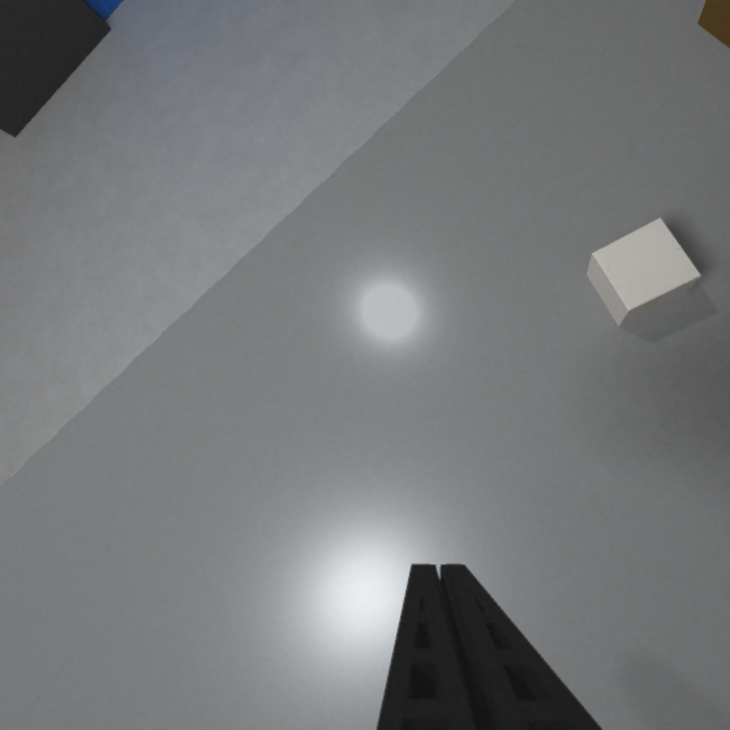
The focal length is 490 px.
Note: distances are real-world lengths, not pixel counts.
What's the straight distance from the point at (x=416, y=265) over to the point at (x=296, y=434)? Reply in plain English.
Measured point to point, the point at (x=416, y=265) and the point at (x=296, y=434) are 0.11 m apart.

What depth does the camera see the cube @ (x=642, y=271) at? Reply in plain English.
The cube @ (x=642, y=271) is at a depth of 0.191 m.

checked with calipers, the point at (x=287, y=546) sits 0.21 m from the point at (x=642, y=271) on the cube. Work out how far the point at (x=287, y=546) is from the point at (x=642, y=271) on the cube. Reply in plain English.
In the real scene, the point at (x=642, y=271) on the cube and the point at (x=287, y=546) are separated by 0.21 m, point to point.

